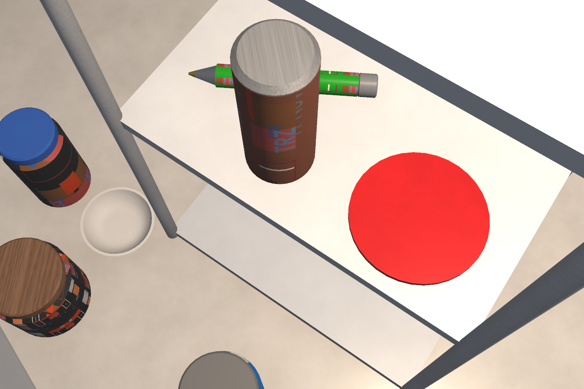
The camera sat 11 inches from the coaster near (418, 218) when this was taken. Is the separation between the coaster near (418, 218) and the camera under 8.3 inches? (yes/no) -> No.
